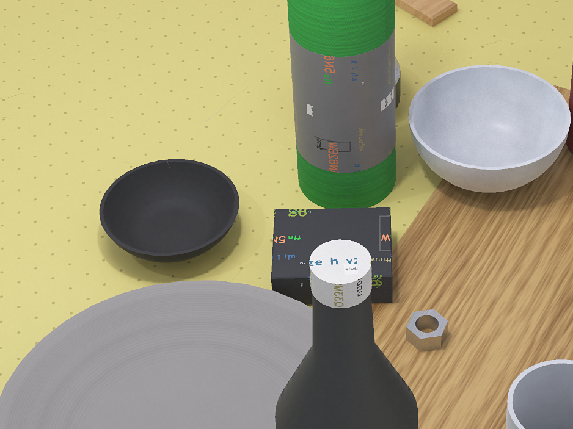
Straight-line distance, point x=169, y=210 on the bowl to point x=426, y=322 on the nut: 228 millimetres.
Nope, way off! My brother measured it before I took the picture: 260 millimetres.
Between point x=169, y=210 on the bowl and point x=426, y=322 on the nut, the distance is 260 millimetres.
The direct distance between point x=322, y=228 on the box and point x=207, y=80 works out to 268 millimetres.
